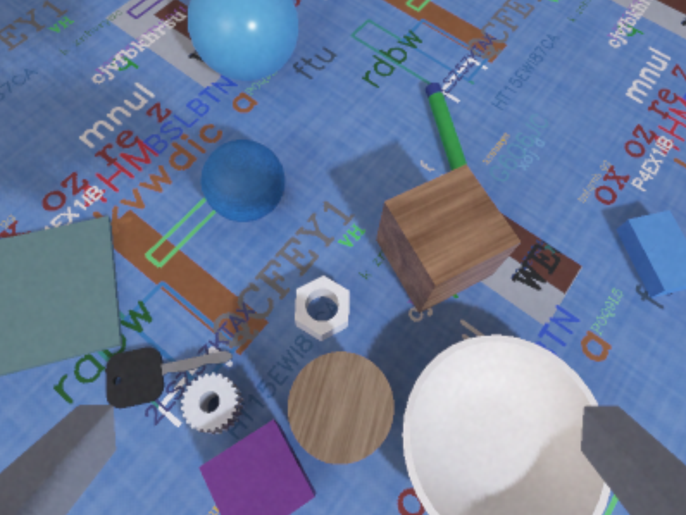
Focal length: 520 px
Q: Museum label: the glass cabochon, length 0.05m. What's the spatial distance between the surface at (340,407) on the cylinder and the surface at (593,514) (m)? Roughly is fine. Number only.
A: 0.11
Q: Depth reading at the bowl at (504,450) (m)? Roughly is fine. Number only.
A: 0.24
